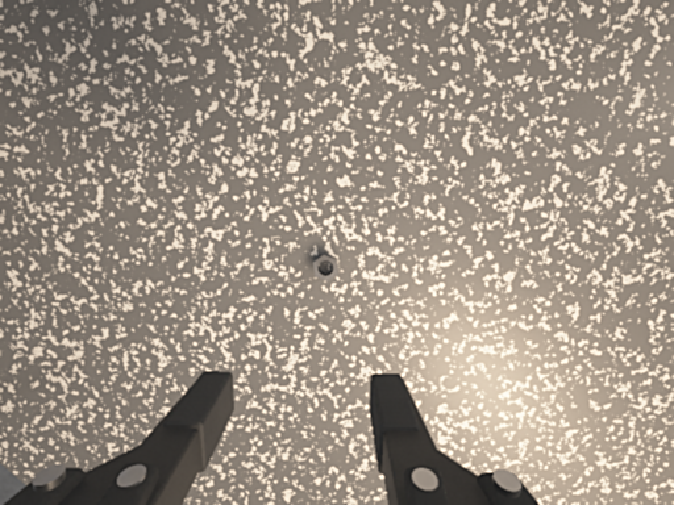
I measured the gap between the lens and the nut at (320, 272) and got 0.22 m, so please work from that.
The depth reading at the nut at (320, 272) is 0.22 m.
